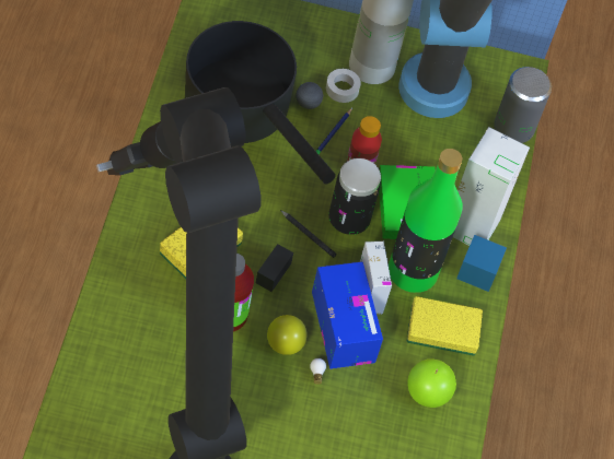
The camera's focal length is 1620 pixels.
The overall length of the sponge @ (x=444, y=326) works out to 0.1 m.
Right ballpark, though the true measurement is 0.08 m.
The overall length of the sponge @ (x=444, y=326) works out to 0.08 m.
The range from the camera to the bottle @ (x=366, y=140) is 1.9 m.
